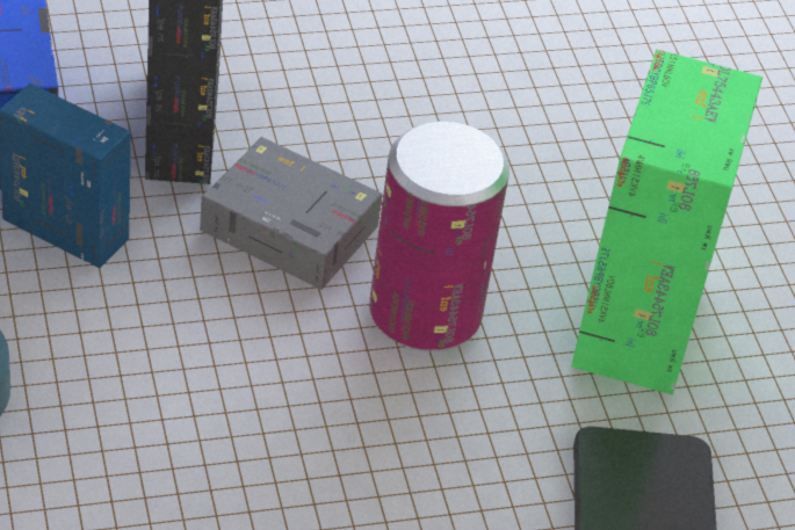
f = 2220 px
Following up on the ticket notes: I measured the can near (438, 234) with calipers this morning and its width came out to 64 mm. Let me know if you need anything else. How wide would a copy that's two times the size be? 128 mm
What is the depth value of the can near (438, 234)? 1201 mm
